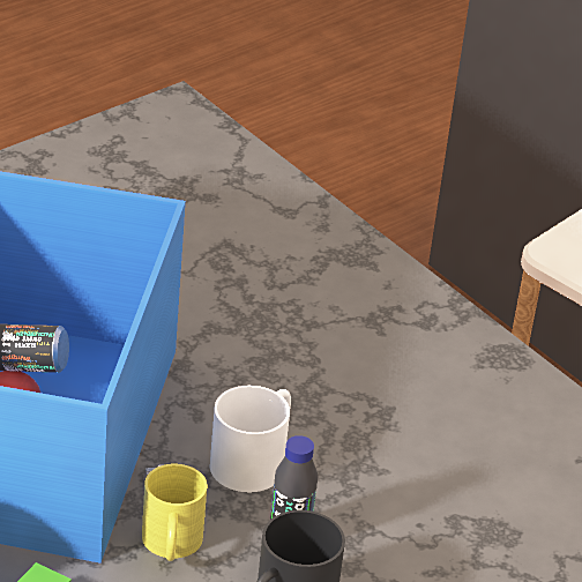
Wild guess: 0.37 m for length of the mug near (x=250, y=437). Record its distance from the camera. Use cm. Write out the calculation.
Physical size ≈ 12.1 cm
Opposite edges: (243, 491), (254, 386)
Size in pixels = √((254 − 243)² + (491 − 386)²) = 106 px
Focal length ≈ 2390 px
Distance = focal length × physical size / size in pixels = 2390 × 12.1 / 106 = 272.8 cm
